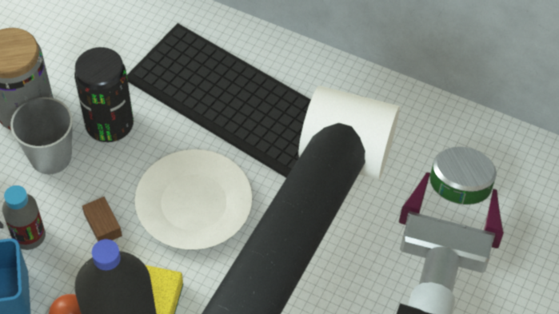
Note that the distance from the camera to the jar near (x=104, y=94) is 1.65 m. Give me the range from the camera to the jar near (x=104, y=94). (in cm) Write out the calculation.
Depth ≈ 165.0 cm (from the question)
No estimate is needed, so the answer is 165.0 cm.
